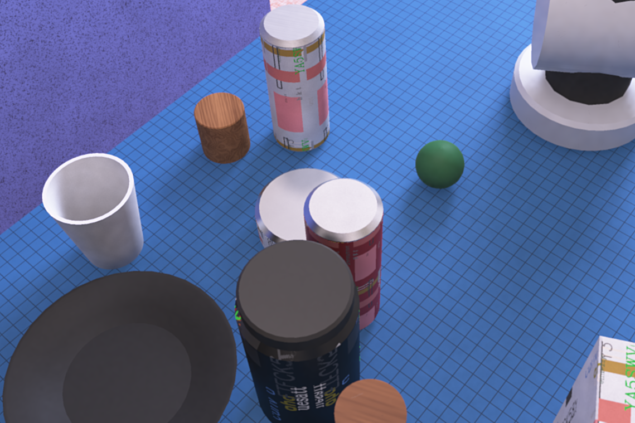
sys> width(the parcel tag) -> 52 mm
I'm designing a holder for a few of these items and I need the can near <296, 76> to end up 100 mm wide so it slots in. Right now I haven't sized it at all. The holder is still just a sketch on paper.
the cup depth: 635 mm.
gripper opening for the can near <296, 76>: 51 mm.
